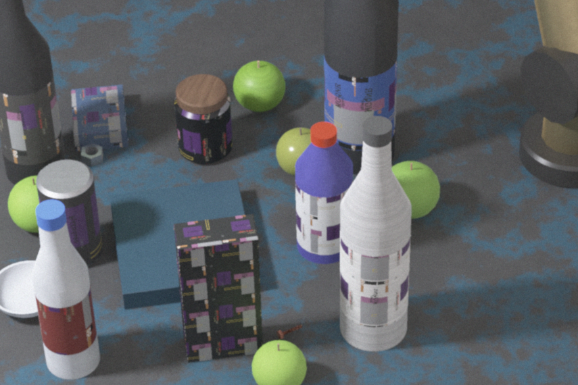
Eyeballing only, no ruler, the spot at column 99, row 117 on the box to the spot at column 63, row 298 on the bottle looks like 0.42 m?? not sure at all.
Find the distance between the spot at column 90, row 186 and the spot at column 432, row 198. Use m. 0.41
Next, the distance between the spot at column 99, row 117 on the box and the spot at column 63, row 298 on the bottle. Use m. 0.43
